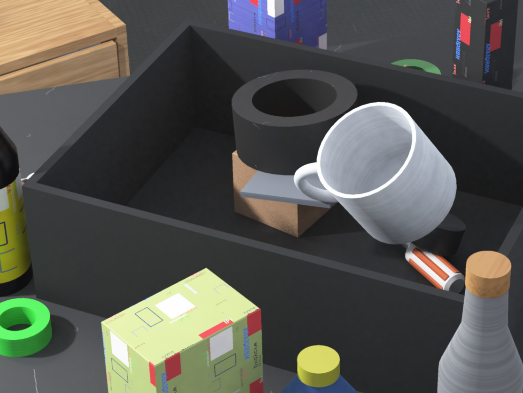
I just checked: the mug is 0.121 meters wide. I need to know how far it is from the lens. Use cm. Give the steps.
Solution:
True size ~ 12.1 cm (given)
Edges: (328, 131), (441, 221)
Size in the image = sqrt((441 - 328)**2 + (221 - 131)**2) = 144 px
Focal length ~ 1690 px
Depth = focal length * true size / size in the image = 1690 * 12.1 / 144 = 142.0 cm
